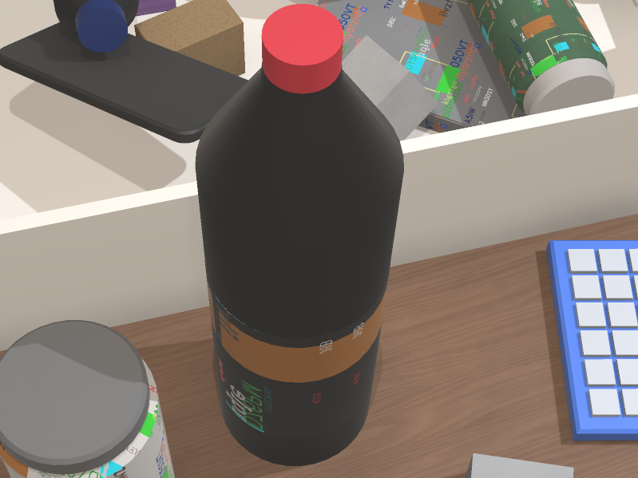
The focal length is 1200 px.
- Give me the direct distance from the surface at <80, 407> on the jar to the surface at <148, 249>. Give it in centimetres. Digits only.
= 14.3
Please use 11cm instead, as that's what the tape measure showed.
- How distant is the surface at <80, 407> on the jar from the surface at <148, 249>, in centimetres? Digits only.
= 11
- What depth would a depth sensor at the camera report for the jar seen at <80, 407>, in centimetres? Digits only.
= 41.4
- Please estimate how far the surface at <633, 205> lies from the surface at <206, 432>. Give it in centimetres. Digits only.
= 23.6
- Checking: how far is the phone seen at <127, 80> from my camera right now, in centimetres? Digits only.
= 55.4
